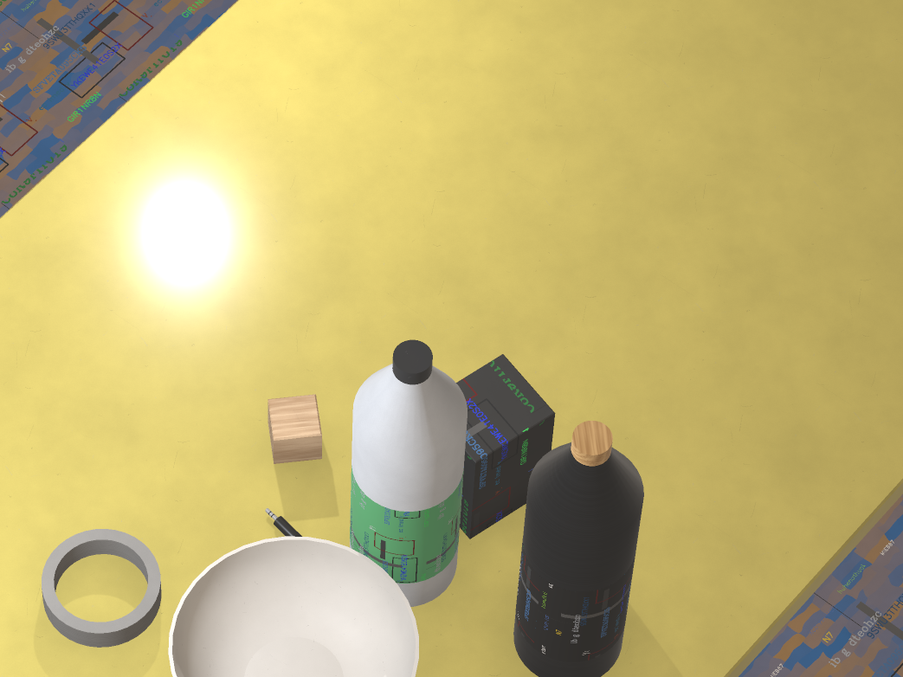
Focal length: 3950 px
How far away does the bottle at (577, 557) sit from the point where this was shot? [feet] 9.8
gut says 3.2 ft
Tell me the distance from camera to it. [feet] 9.8
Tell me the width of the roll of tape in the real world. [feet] 0.3
